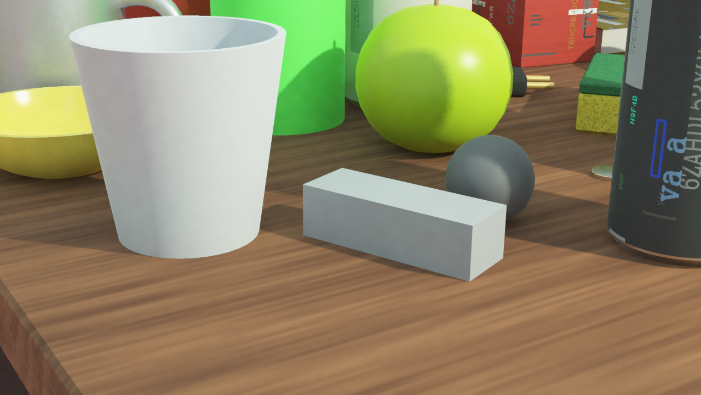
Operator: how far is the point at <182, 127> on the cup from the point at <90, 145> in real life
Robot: 10.1cm.
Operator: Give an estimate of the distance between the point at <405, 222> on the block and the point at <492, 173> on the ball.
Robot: 4.5cm.
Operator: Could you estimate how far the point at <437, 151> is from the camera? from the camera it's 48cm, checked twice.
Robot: 48cm.
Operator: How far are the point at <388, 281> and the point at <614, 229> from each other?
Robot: 9.5cm.
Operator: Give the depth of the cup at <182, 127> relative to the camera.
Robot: 33.5cm.
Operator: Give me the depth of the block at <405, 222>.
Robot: 35.2cm.
